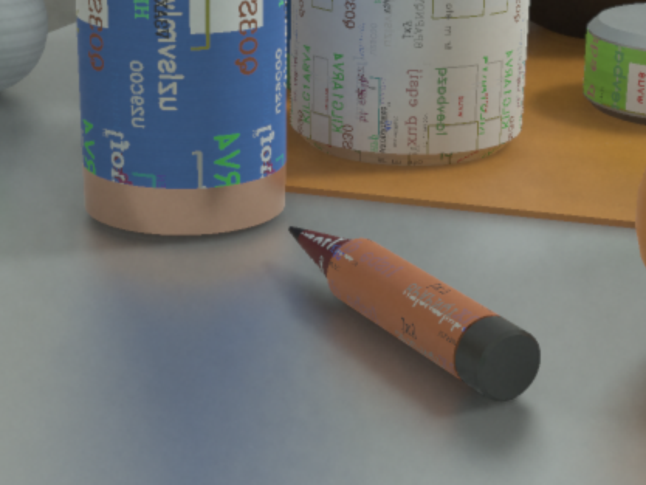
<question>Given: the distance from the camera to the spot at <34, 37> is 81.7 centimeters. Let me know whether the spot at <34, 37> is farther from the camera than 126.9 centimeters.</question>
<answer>No.</answer>
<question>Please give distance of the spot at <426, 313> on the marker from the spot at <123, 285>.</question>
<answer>12.6 centimeters.</answer>
